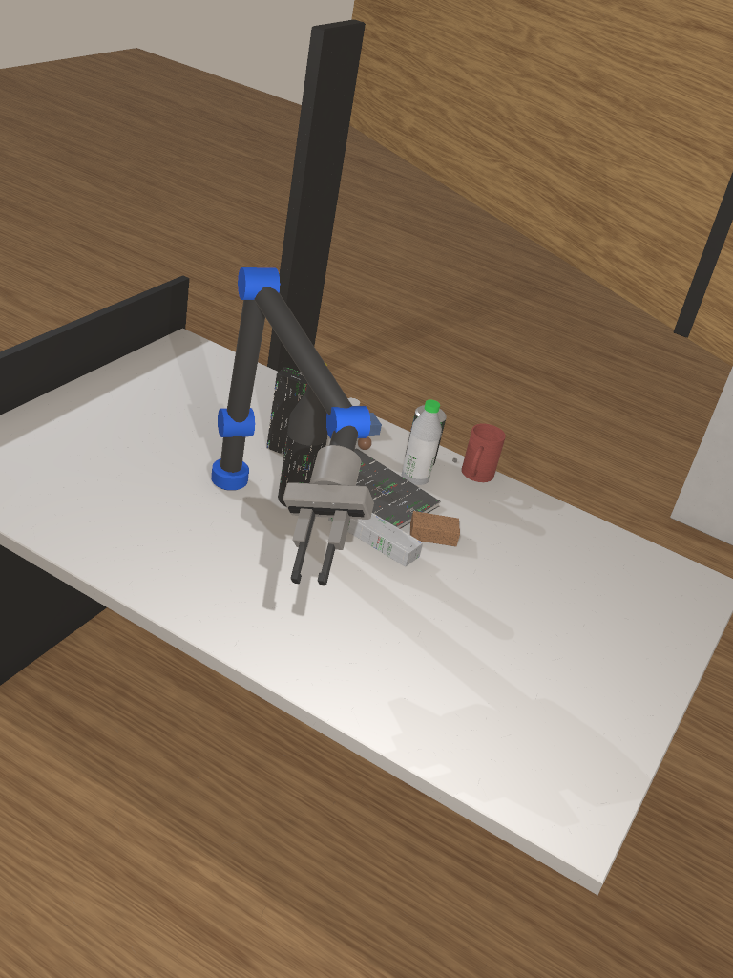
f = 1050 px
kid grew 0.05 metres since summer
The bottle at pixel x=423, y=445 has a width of 0.06 metres.
